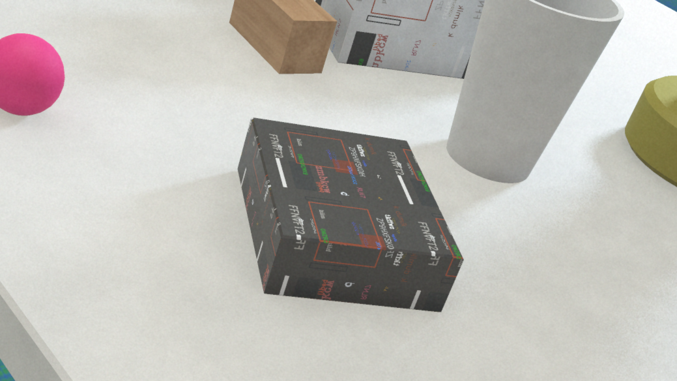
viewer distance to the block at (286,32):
56.1 cm.
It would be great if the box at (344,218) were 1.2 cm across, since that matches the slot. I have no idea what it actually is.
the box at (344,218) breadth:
8.6 cm.
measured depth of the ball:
44.2 cm.
